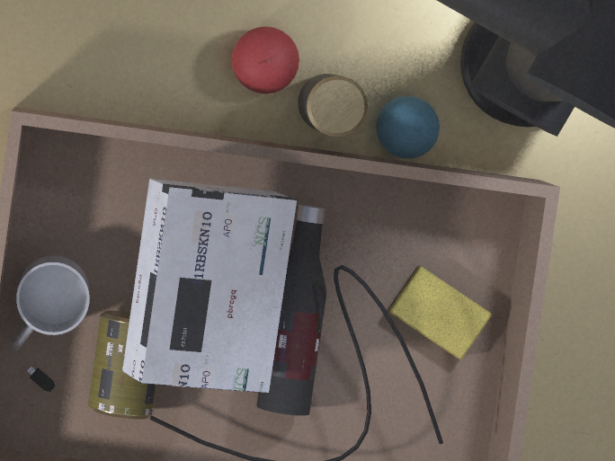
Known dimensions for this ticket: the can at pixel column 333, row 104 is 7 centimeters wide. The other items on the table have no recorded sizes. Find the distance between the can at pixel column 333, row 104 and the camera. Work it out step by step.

Actual span = 7.0 cm, as given
Opposite edges: (302, 89), (363, 119)
Span in the image = √((363 - 302)² + (119 - 89)²) = 68 px
Focal length ≈ 2440 px
Distance from the camera = focal length × actual span / span in the image = 2440 × 7.0 / 68 = 251.2 cm
